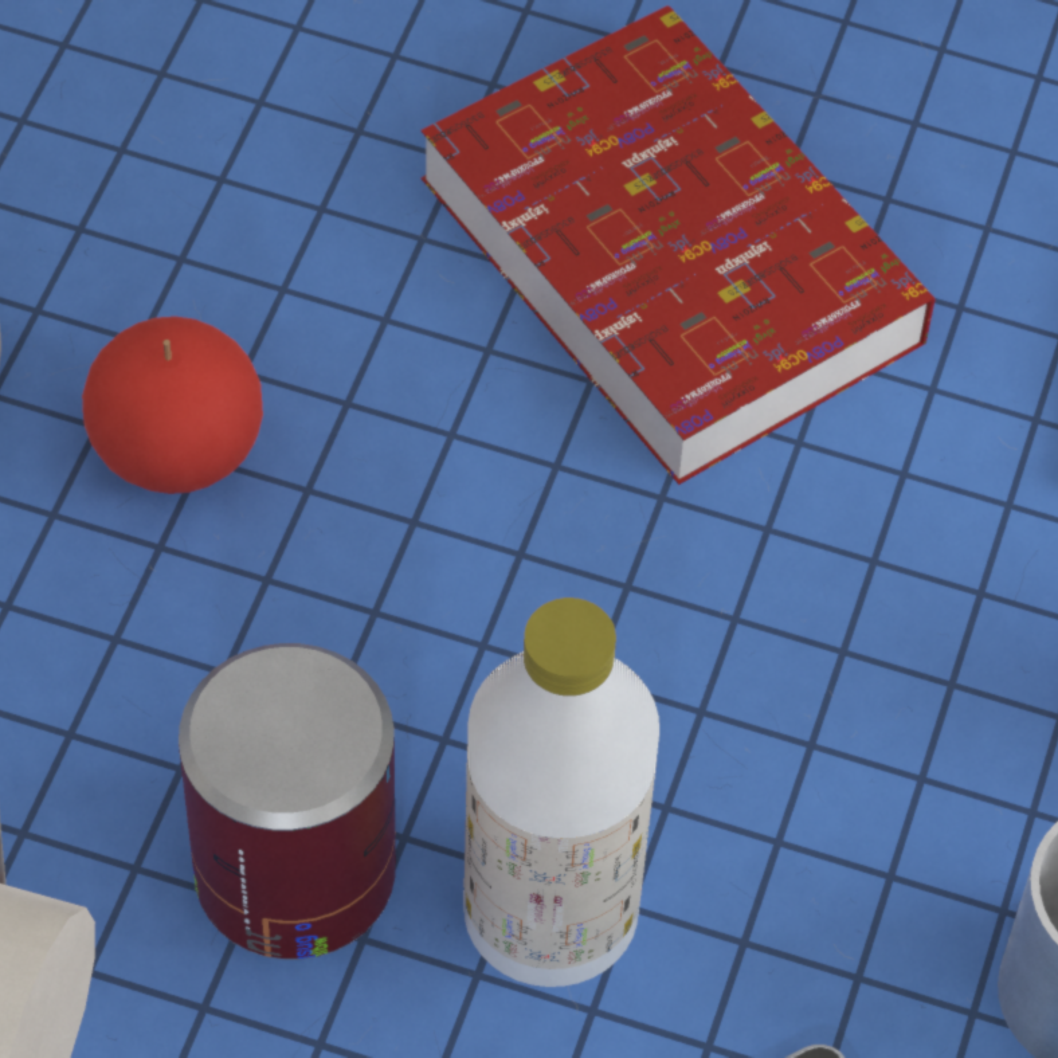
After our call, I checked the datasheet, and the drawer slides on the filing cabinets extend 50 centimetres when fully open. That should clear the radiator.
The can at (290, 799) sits 122 centimetres from the camera.
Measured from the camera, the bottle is 119 centimetres away.
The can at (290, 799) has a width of 7 centimetres.
